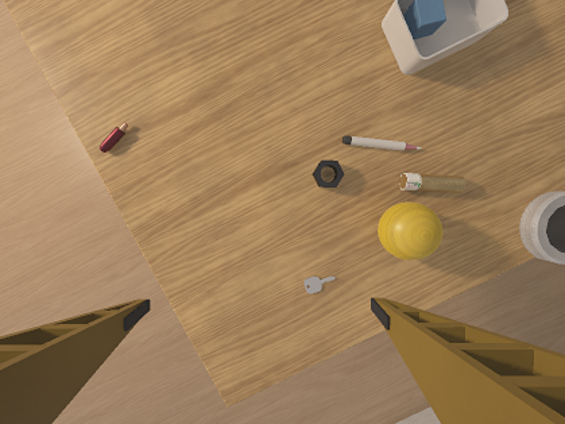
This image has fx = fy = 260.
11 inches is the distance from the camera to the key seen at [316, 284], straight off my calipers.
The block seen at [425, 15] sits 9 inches from the camera.
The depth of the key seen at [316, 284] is 11 inches.
